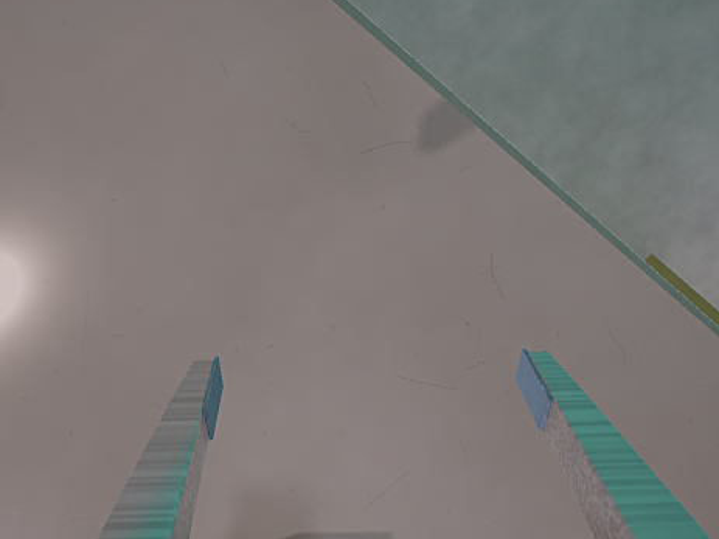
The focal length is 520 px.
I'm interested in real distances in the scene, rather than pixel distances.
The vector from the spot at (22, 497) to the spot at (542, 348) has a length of 20.1 cm.
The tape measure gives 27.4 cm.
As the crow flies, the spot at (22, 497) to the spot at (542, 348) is 27.4 cm.
